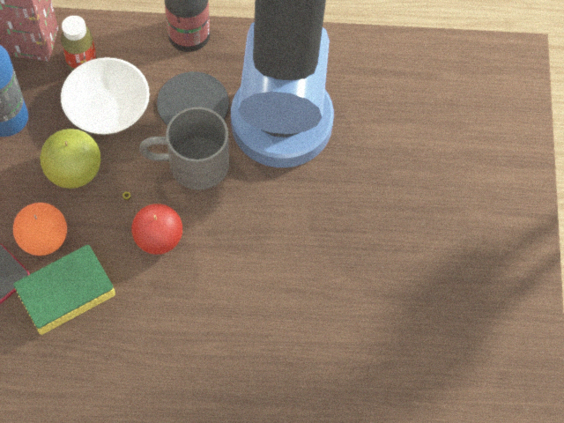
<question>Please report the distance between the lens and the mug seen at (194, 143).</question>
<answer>About 1.6 metres from the camera.</answer>
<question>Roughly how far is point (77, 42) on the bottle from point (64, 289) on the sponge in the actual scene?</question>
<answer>The distance is about 0.3 metres.</answer>
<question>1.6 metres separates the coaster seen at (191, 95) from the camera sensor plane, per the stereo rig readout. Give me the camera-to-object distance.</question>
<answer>Using the given value, 1.6 metres.</answer>
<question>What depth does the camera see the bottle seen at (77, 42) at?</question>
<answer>Depth: 1.6 metres.</answer>
